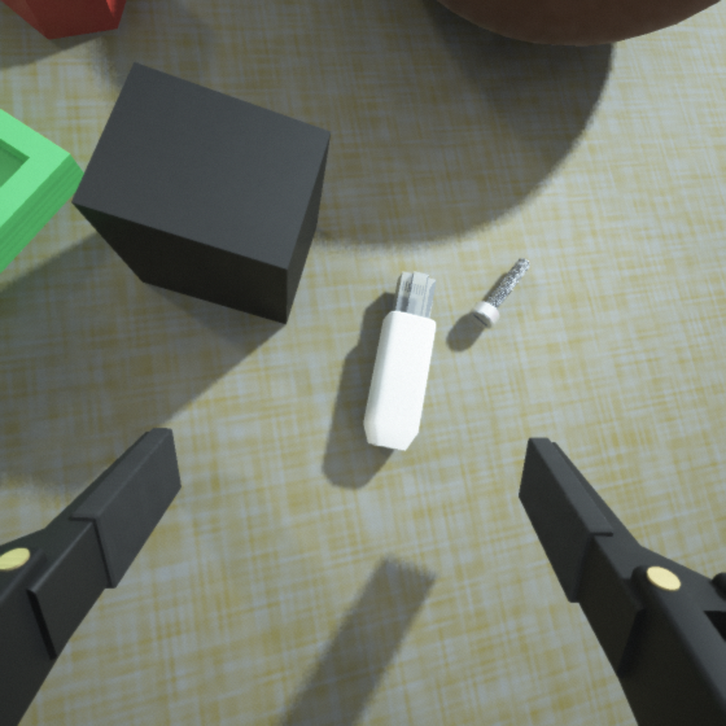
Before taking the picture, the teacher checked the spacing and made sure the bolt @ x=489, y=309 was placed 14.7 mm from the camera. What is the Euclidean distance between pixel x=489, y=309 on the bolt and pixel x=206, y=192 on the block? That's roughly 9.4 centimeters.
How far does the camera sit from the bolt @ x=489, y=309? It looks closer to 14.7 centimeters, so I'd double-check that 14.7 mm.
